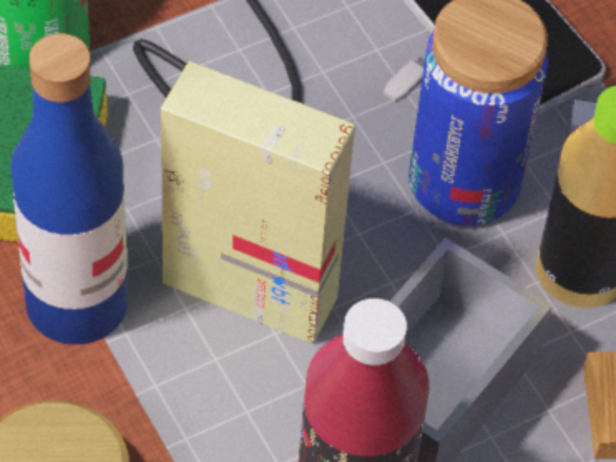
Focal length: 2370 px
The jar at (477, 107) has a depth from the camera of 132 cm.
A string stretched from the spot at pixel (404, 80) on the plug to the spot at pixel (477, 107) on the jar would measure 16.1 cm.
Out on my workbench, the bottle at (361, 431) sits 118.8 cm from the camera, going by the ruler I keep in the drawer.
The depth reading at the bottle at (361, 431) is 118.8 cm.
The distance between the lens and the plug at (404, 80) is 147.5 cm.
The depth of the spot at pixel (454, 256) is 135.1 cm.
